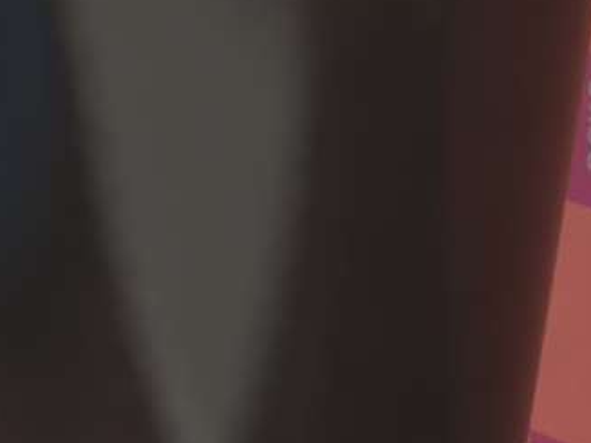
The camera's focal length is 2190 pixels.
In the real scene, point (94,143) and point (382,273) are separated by 3.2 centimeters, point to point.
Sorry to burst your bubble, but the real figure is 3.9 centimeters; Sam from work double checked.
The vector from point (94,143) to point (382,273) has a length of 3.9 centimeters.
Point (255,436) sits 27.4 centimeters from the camera.
